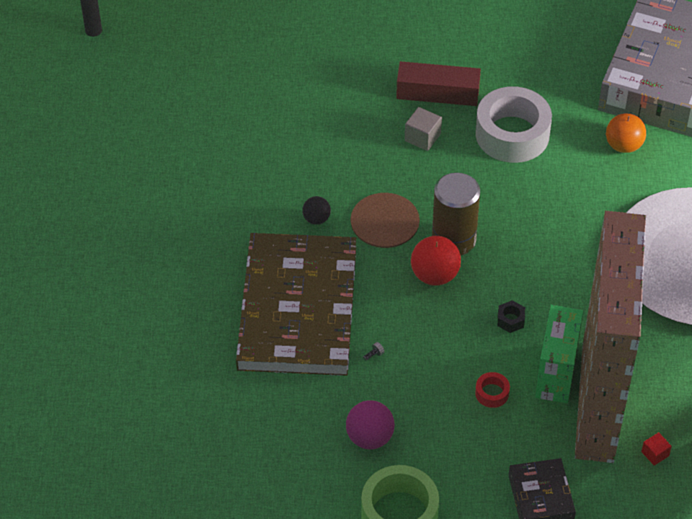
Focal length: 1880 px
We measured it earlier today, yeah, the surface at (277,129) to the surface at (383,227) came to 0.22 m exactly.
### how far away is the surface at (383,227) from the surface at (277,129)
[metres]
0.22 m.

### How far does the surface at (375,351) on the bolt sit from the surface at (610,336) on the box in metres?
0.38 m.

